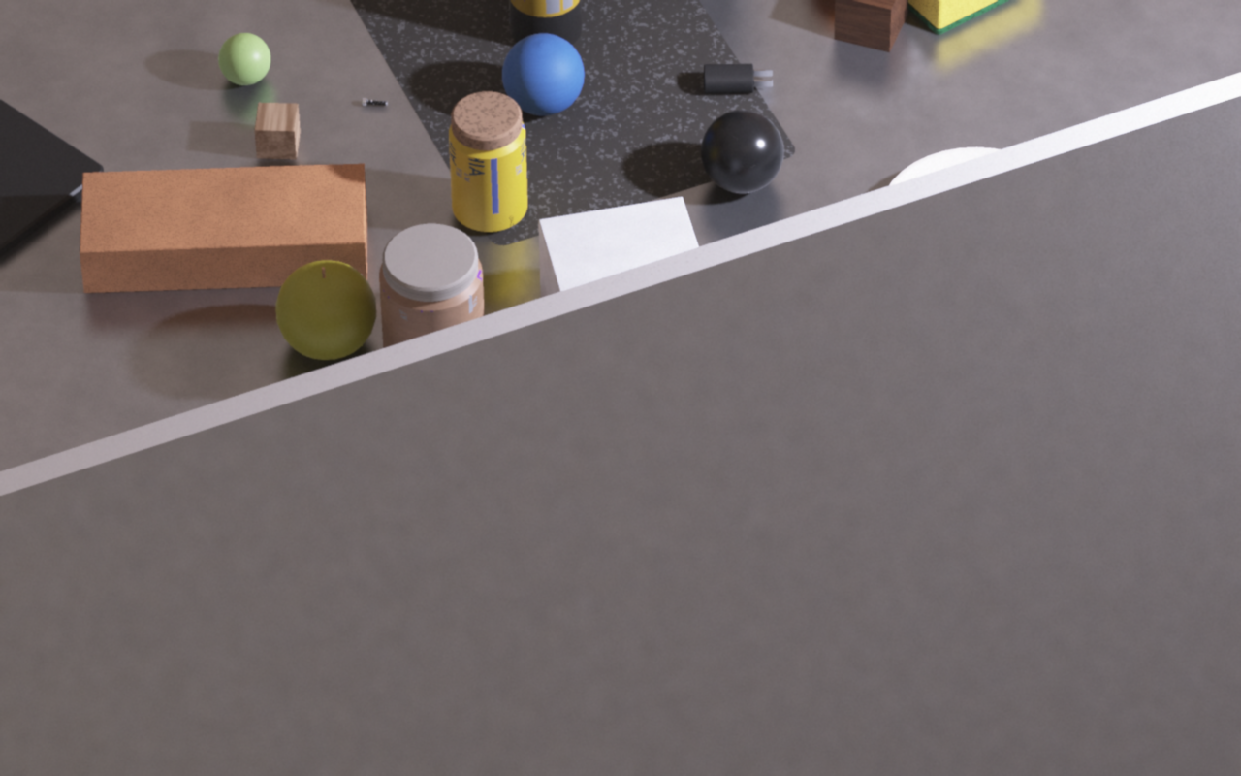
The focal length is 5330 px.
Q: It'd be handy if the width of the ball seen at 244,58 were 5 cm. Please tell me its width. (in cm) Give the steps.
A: Distance ≈ 434.7 cm
Edges: (218, 59), (270, 59)
Size in pixels = 270 - 218 = 52 px
Physical size = distance * size in pixels / focal length = 434.7 * 52 / 5330 = 4.2 cm
